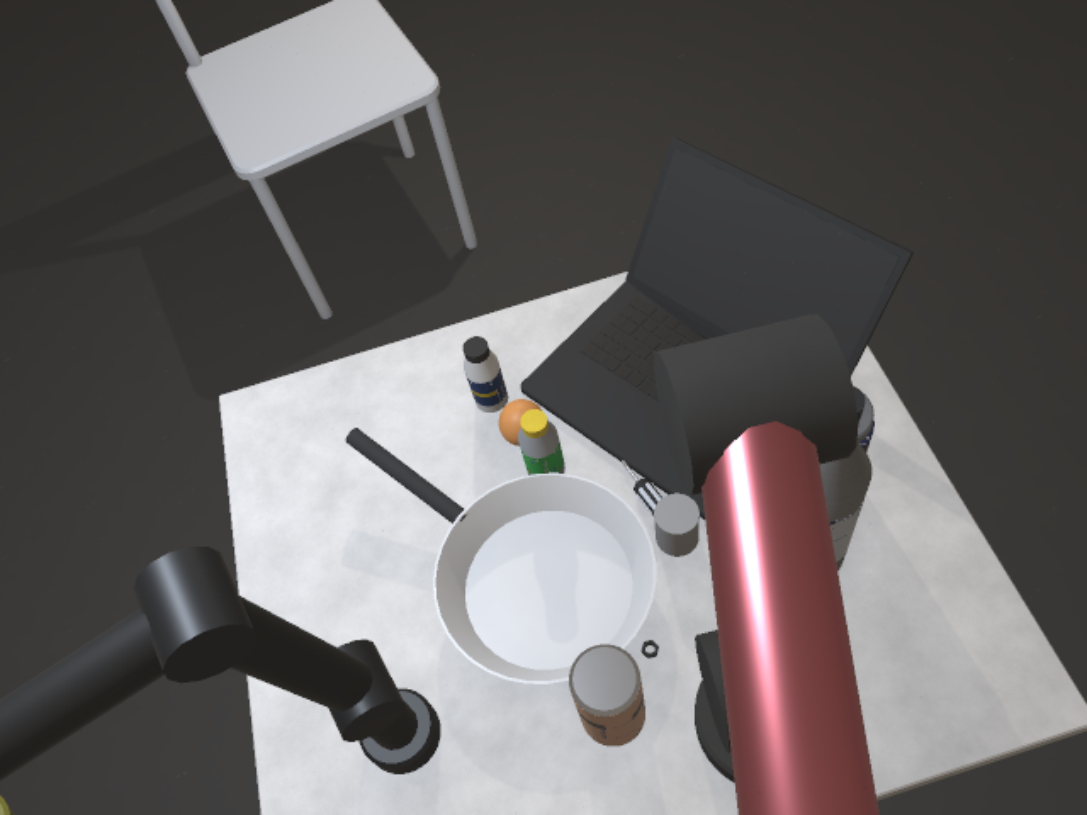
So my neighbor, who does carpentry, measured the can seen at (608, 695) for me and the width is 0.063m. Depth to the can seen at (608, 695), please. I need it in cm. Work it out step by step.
Physical size = 6.3 cm (given)
Endpoints: (575, 706), (641, 684)
Apparent size = √((641 - 575)² + (706 - 684)²) = 70 px
Focal length ≈ 940 px
Depth = focal length × physical size / apparent size = 940 × 6.3 / 70 = 84.6 cm
